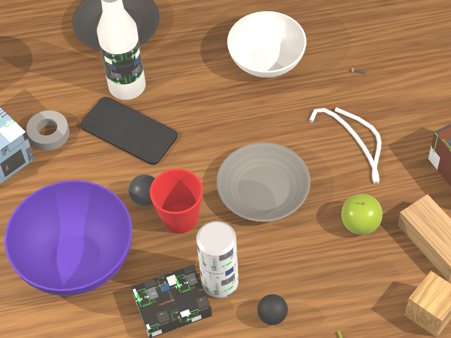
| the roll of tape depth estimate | 1.69m |
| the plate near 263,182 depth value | 1.64m |
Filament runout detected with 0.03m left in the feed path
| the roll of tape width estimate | 0.06m |
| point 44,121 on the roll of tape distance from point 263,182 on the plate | 0.36m |
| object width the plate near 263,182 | 0.14m |
